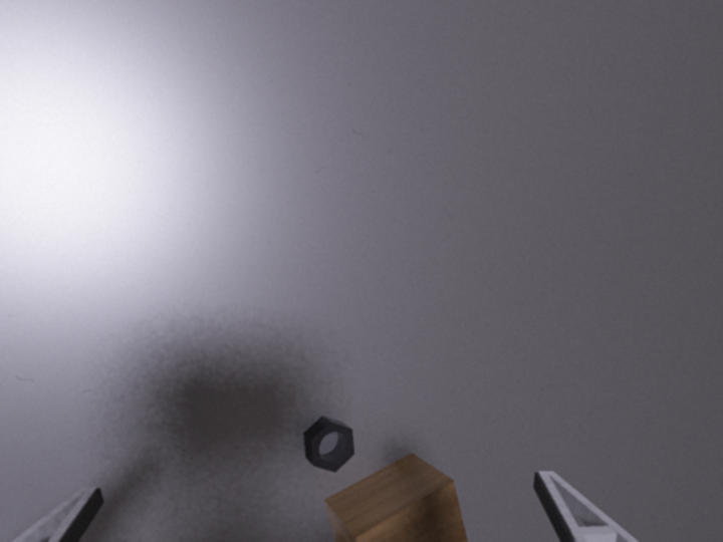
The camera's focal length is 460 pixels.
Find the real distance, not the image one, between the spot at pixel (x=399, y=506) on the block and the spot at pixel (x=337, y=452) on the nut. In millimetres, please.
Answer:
Roughly 34 millimeters.
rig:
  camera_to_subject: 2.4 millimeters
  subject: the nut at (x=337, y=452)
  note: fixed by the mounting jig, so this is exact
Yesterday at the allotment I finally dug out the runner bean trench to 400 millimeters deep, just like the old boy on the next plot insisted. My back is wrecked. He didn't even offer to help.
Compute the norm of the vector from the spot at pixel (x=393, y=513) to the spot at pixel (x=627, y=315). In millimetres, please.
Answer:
The distance is about 208 millimeters.
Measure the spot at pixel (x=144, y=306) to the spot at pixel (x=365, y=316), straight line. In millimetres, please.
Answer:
That's roughly 93 millimeters.
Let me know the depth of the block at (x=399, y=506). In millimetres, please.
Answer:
It's roughly 187 millimeters from the lens.
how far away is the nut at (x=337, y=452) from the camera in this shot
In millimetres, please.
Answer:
About 202 millimeters, going by the photo. Is 2.4 millimeters a typo?
